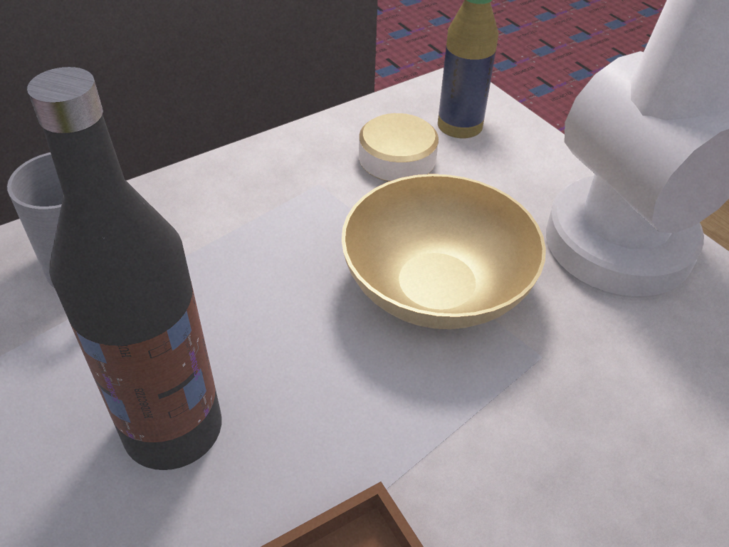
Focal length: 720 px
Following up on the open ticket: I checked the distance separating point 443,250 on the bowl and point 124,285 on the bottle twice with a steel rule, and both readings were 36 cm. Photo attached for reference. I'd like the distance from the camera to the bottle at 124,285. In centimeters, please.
39.3
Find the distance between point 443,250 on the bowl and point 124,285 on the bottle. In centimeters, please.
36
